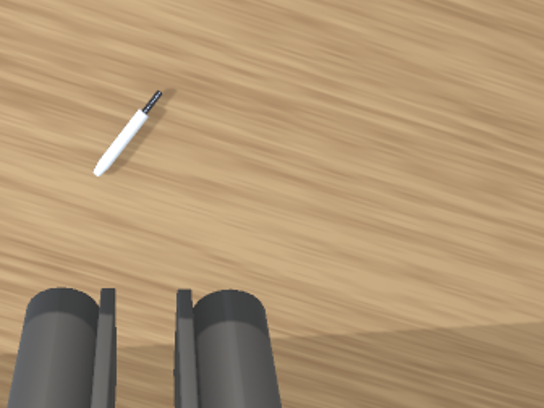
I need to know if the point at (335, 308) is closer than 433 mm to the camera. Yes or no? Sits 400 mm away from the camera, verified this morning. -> Yes
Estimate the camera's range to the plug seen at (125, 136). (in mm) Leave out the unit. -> 356
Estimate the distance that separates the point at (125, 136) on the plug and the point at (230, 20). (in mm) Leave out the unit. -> 73
